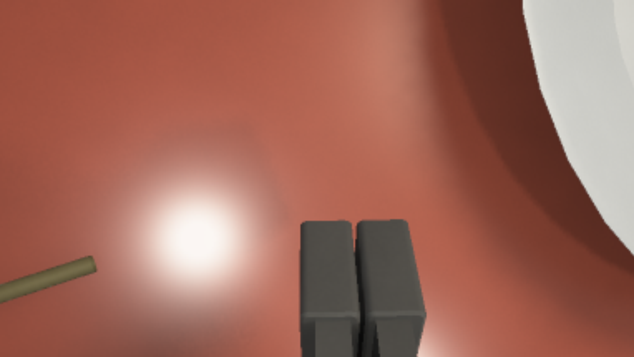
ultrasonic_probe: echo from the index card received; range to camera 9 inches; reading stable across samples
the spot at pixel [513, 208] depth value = 6 inches
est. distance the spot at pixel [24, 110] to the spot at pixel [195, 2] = 2 inches
